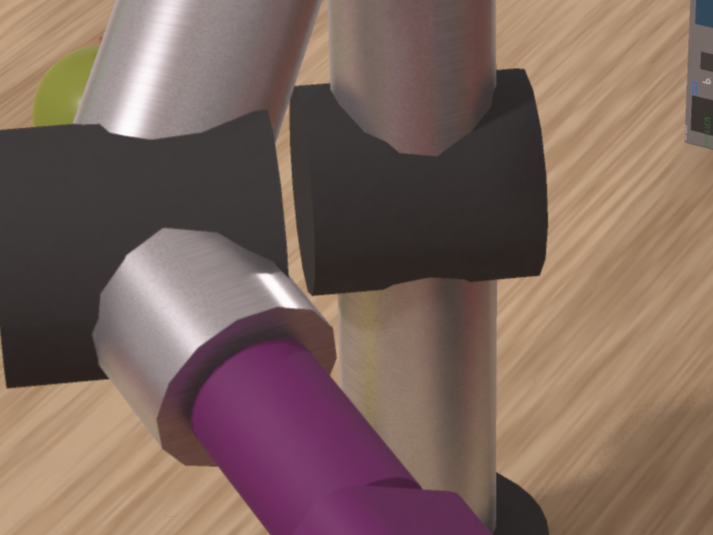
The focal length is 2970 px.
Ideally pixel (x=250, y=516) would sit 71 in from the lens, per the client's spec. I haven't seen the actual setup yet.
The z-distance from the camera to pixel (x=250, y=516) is 51 in.
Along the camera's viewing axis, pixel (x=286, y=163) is 61 in out.
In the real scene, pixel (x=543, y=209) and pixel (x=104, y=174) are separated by 10 in, point to point.
